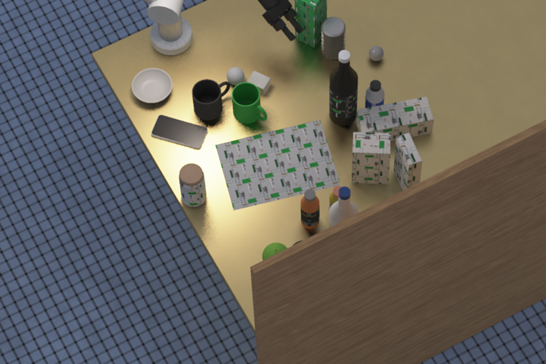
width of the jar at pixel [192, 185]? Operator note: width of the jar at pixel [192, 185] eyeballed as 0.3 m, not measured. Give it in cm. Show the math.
Depth ≈ 467.7 cm
Edge pixels: (180, 186), (204, 183)
Span in the image = √((204 − 180)² + (186 − 183)²) = 24 px
Focal length ≈ 1780 px
True span = depth × span in the image / focal length = 467.7 × 24 / 1780 = 6.3 cm
